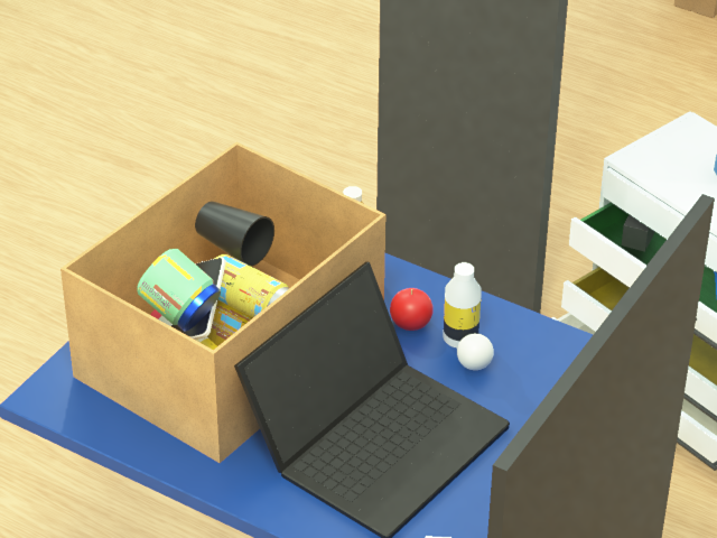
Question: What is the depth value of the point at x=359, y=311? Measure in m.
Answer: 2.99

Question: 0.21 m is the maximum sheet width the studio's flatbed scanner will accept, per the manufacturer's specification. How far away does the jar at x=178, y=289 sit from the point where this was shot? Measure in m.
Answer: 2.86

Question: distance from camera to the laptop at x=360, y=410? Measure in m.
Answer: 2.99

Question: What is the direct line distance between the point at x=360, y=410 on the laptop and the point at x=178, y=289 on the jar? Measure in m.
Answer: 0.35

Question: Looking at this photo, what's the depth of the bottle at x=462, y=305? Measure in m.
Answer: 3.06

